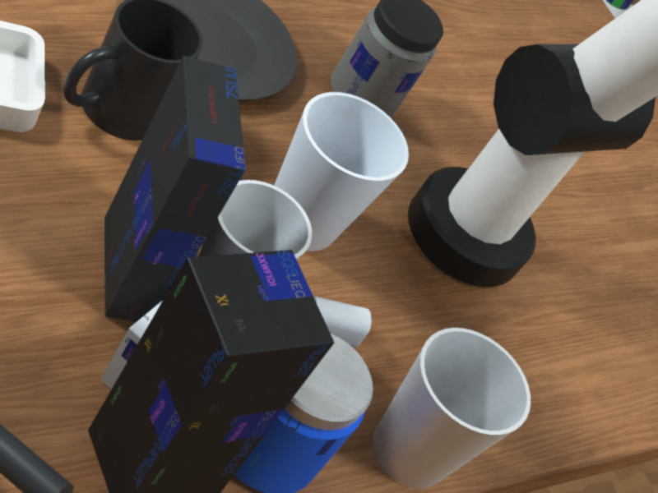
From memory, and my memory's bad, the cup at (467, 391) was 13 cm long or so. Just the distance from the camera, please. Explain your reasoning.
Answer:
True span ≈ 12.3 cm
Opposite edges: (374, 450), (511, 356)
Span in the image = √((511 − 374)² + (450 − 356)²) = 166 px
Focal length ≈ 1330 px
Depth = focal length × true span / span in the image = 1330 × 12.3 / 166 = 98.5 cm
